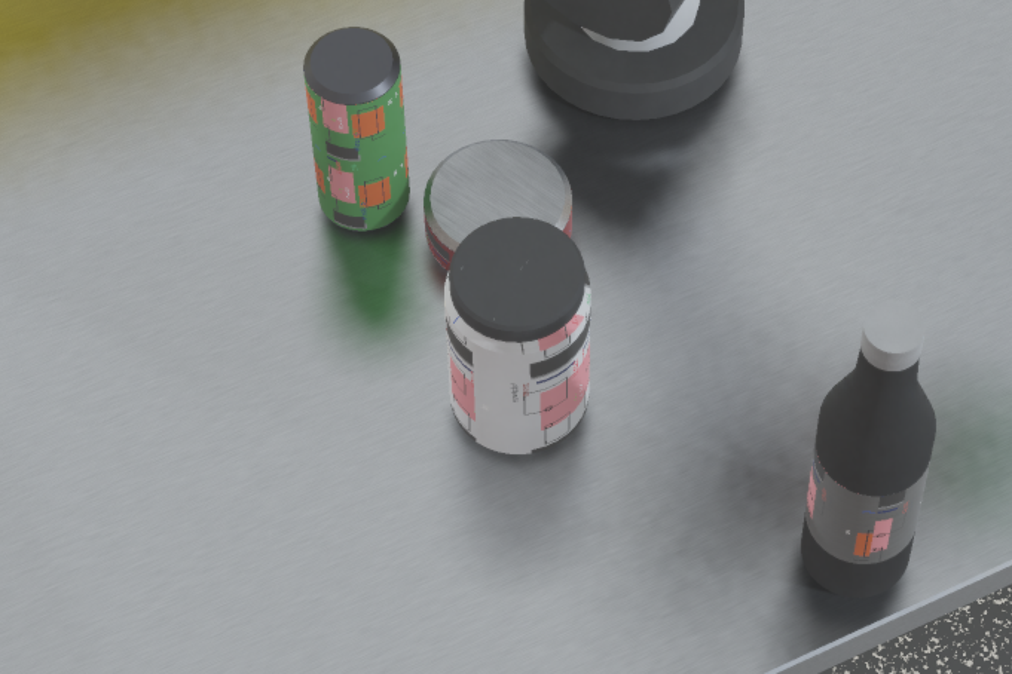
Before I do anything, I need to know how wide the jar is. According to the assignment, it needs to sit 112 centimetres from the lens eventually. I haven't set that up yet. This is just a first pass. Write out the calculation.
Distance from the camera ~ 155.5 cm
Opposite edges: (446, 335), (589, 335)
Size in pixels = 589 - 446 = 143 px
Focal length ~ 2950 px
Physical size = distance from the camera * size in pixels / focal length = 155.5 * 143 / 2950 = 7.5 cm
